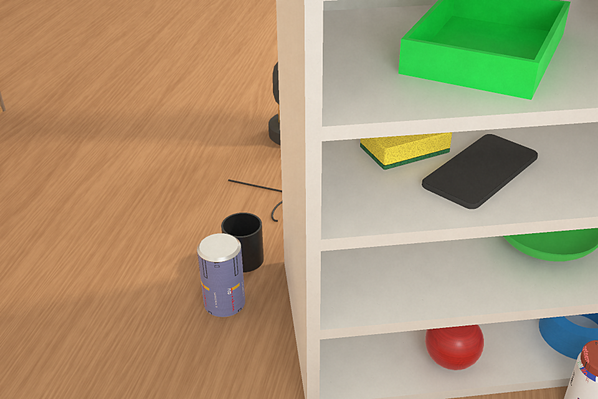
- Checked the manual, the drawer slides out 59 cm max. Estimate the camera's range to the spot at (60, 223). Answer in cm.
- Around 128 cm
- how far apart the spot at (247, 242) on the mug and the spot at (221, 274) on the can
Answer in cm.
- Around 12 cm
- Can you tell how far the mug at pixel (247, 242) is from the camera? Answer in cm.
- Around 112 cm
